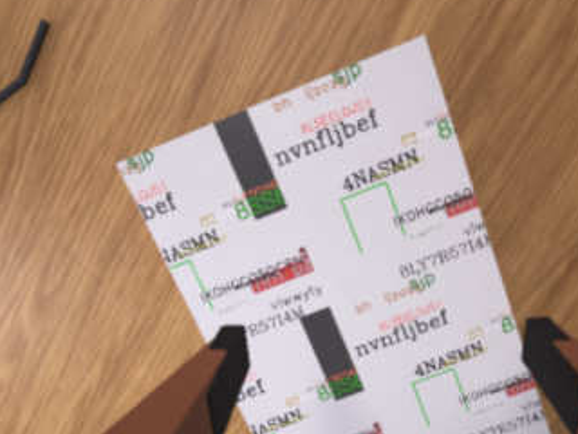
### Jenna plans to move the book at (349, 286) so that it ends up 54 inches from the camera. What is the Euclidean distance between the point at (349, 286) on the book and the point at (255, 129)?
3.6 inches.

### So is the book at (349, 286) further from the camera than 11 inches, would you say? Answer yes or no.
No.

